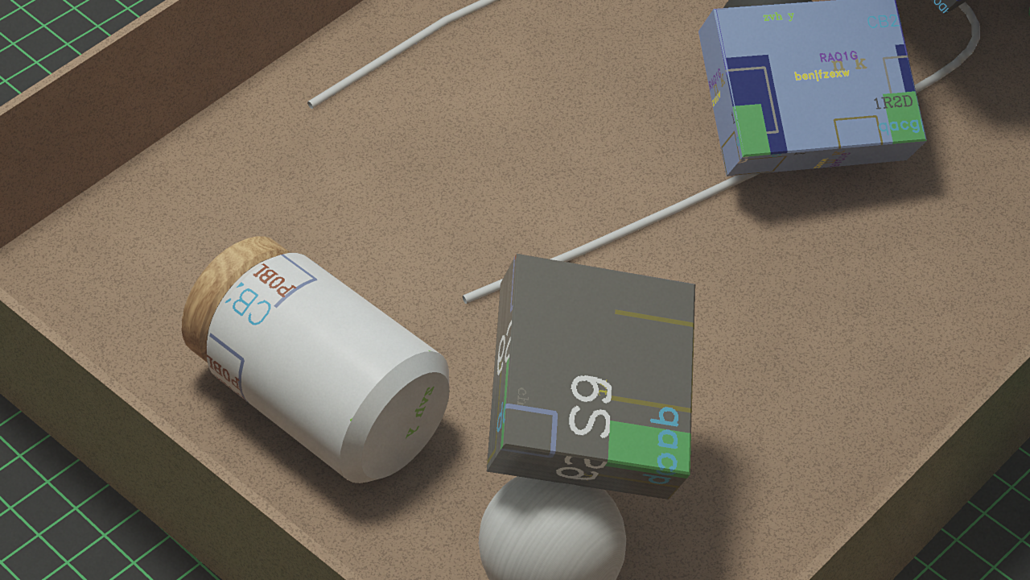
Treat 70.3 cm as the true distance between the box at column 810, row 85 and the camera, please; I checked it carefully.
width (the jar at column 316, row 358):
4.4 cm.
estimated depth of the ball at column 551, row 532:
58.8 cm.
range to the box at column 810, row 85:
70.3 cm.
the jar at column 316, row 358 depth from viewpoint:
62.1 cm.
